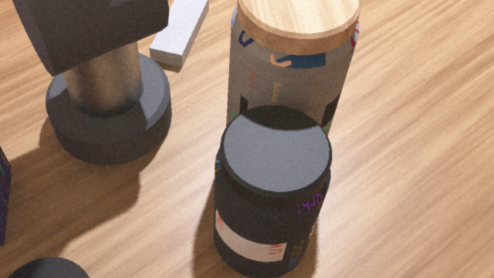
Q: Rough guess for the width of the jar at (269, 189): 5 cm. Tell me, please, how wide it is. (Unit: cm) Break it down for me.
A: Depth ≈ 27.9 cm
Opposite edges: (214, 176), (321, 206)
Size in the image = √((321 − 214)² + (206 − 176)²) = 111 px
Focal length ≈ 530 px
Actual size = depth × size in the image ÷ focal length = 27.9 × 111 ÷ 530 = 5.8 cm
